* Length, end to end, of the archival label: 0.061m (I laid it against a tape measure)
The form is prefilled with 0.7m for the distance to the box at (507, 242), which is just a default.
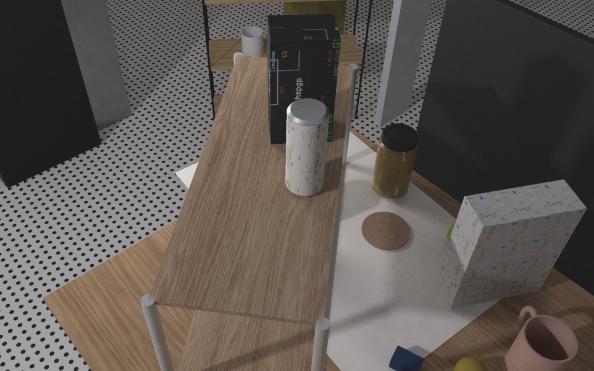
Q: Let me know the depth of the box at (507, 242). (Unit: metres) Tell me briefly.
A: About 0.844m from the camera.
